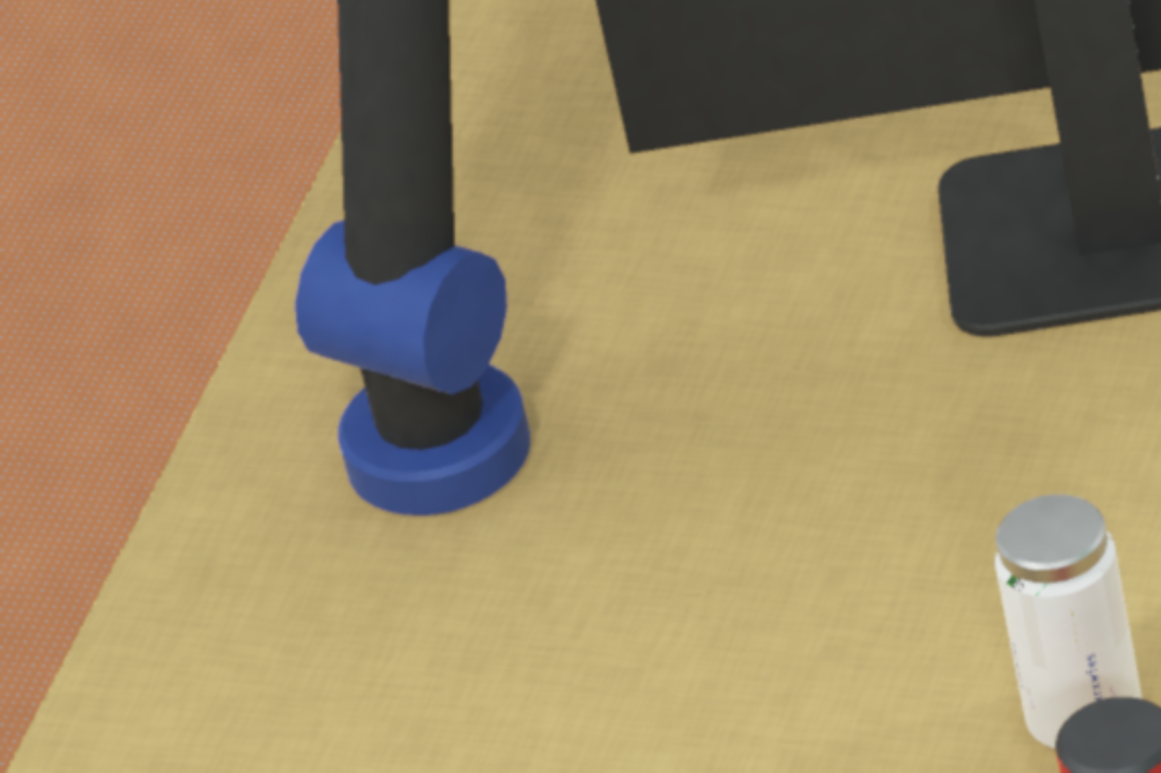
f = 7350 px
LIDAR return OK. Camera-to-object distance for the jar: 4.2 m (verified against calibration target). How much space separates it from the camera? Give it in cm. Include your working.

Distance = 420.0 cm (given)
So the depth is 420.0 cm.
